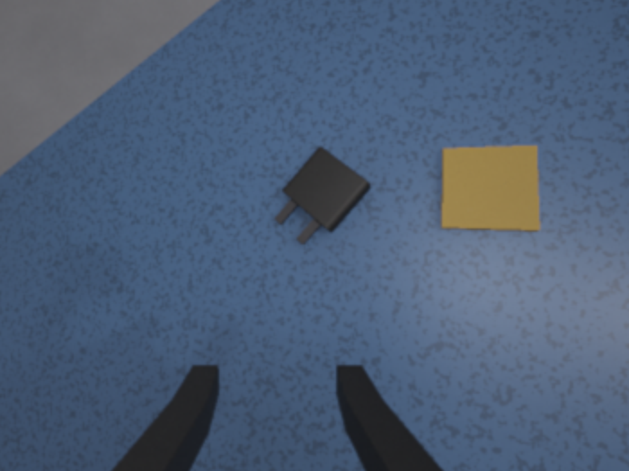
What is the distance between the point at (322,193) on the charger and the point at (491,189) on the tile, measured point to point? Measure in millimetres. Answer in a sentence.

The straight-line distance between the point at (322,193) on the charger and the point at (491,189) on the tile is 103 millimeters.

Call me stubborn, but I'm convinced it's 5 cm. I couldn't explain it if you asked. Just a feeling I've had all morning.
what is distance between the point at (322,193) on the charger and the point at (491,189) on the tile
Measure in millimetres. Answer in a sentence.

Between the point at (322,193) on the charger and the point at (491,189) on the tile, the distance is 103 millimeters.

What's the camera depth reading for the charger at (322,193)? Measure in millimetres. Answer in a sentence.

The charger at (322,193) has a depth from the camera of 245 millimeters.

